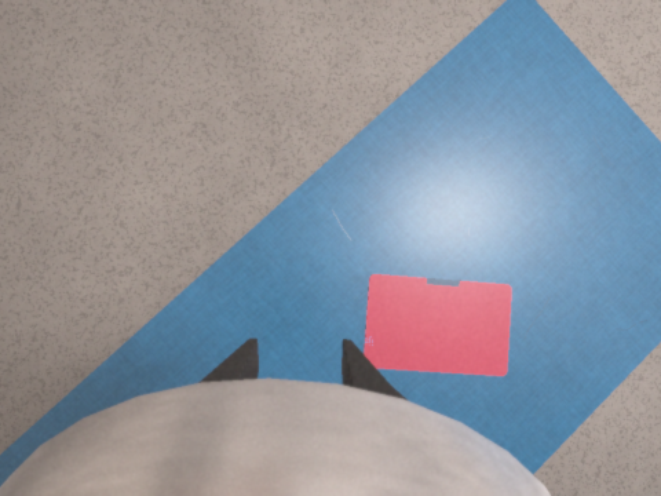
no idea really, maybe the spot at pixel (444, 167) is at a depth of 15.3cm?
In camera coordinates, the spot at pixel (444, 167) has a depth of 21.1cm.
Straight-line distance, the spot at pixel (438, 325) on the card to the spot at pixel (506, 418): 6.8cm.
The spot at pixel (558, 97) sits 22.1cm from the camera.
